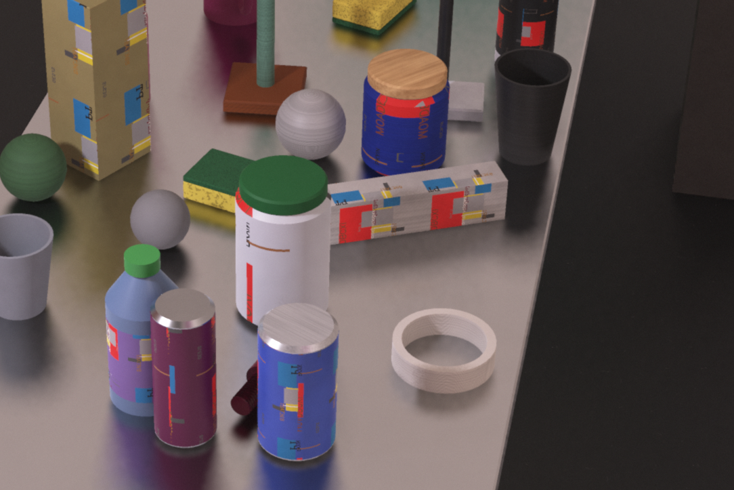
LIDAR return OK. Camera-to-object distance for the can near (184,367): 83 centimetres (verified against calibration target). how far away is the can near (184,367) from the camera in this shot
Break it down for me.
Depth ≈ 83.0 cm (given)
So the depth is 83.0 cm.
